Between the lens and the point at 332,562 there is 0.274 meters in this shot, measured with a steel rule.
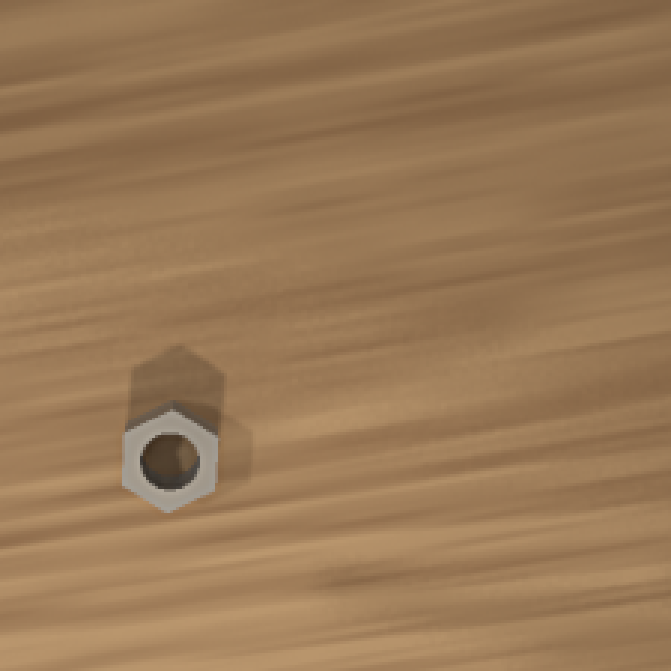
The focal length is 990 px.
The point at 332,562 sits 0.274 meters from the camera.
